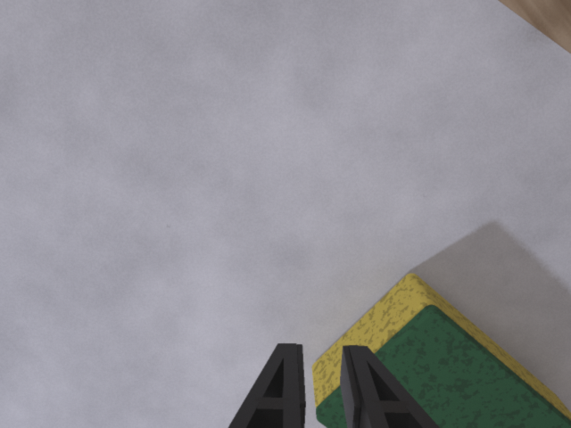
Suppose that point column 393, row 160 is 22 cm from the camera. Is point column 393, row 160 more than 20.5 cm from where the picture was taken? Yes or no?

yes

